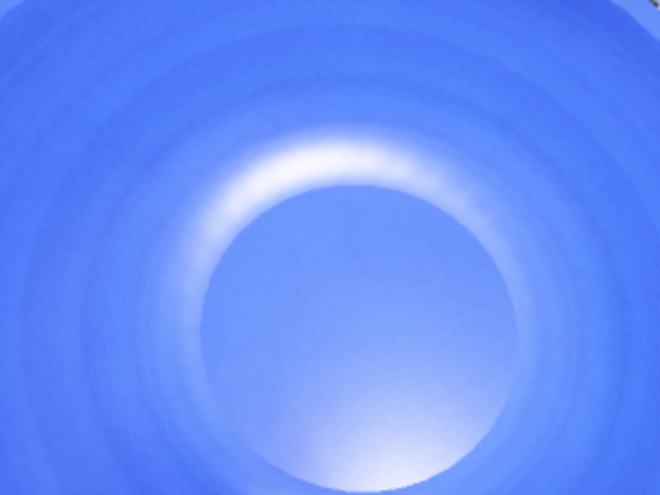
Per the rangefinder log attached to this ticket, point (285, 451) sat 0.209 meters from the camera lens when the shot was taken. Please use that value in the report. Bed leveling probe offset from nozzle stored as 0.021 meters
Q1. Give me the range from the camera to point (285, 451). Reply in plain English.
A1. It's 0.209 meters.

